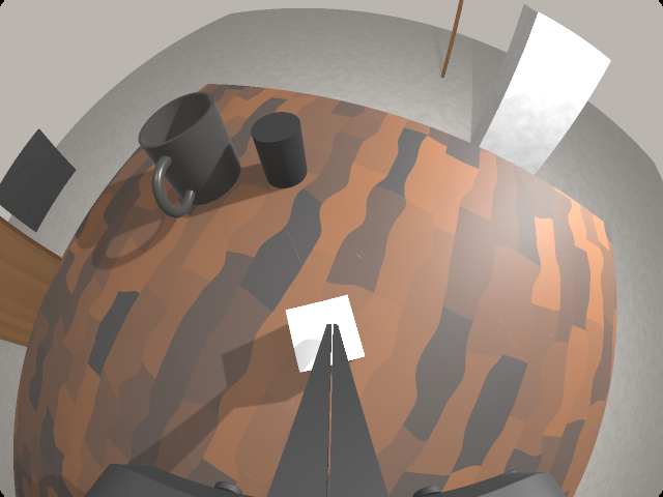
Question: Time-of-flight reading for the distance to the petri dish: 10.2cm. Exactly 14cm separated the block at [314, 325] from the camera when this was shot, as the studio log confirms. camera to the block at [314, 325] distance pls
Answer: 14cm

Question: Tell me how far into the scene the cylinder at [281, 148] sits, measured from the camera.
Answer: ~18.3cm

